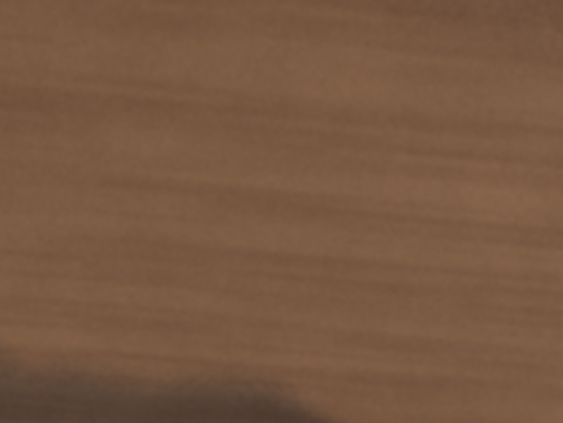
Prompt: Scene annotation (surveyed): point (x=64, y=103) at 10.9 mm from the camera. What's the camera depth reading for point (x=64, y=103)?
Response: That 10.9 mm doesn't fit this picture. I'd estimate 10.9 cm.

